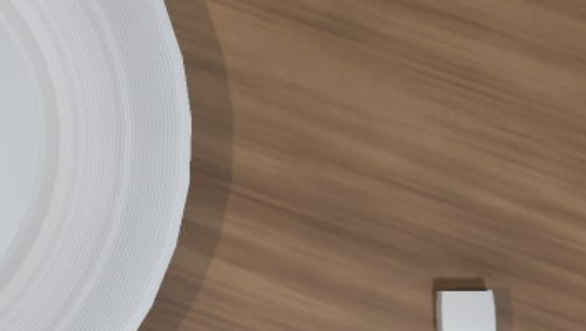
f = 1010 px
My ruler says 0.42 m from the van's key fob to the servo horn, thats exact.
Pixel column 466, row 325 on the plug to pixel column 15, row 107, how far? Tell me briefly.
Pixel column 466, row 325 on the plug and pixel column 15, row 107 are 0.18 m apart.
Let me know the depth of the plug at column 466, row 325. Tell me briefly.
The camera is separated from the plug at column 466, row 325 by 0.367 m.
